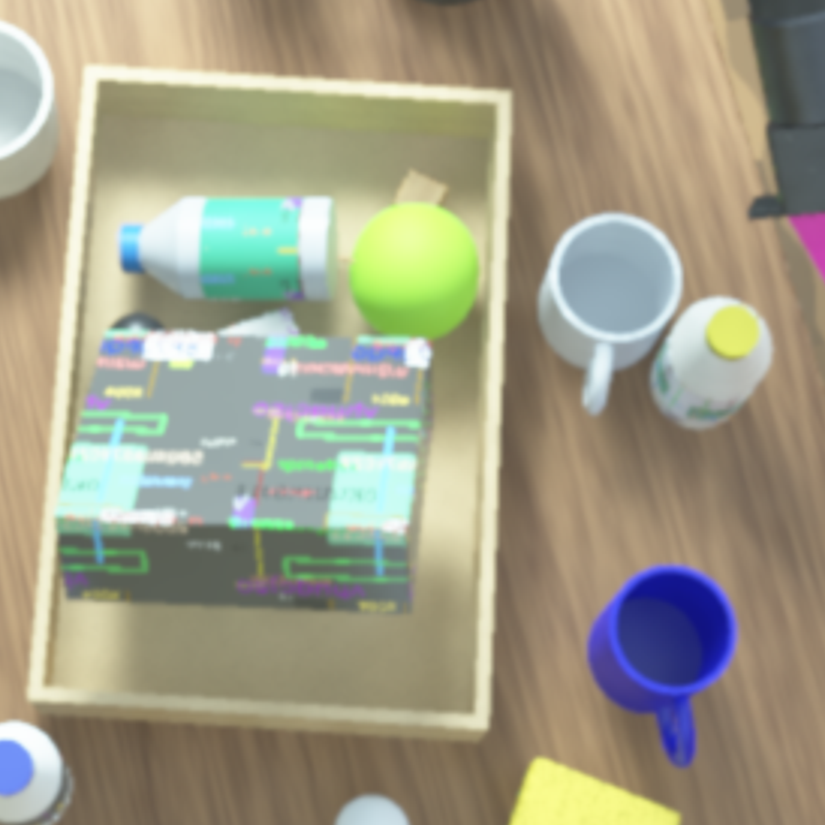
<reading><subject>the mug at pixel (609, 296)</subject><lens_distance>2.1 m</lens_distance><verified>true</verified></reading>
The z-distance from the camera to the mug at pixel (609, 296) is 2.1 m.
